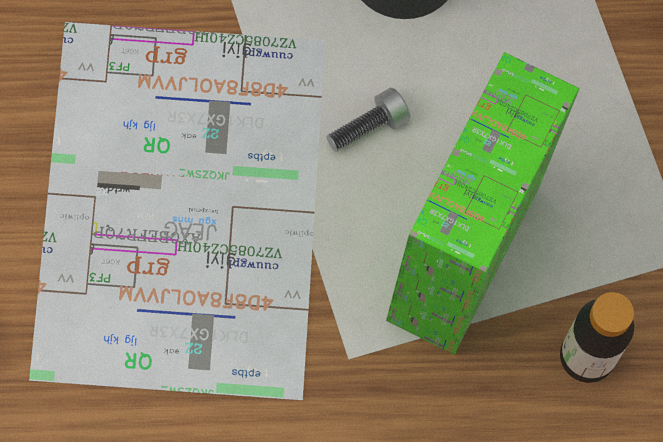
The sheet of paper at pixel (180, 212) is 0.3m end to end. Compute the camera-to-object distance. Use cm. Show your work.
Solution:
Real span ≈ 30.0 cm (given)
Edges: (165, 389), (191, 30)
Apparent span = √((191 - 165)² + (389 - 30)²) = 360 px
Focal length ≈ 2480 px
Distance from the camera = focal length × real span / apparent span = 2480 × 30.0 / 360 = 206.7 cm
